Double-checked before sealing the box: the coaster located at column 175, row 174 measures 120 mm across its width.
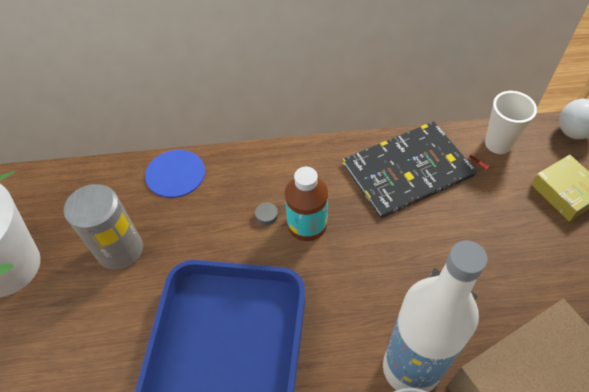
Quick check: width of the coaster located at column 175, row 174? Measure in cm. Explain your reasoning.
True size = 12.0 cm (from the question)
There's nothing to calculate: the width is 12.0 cm.
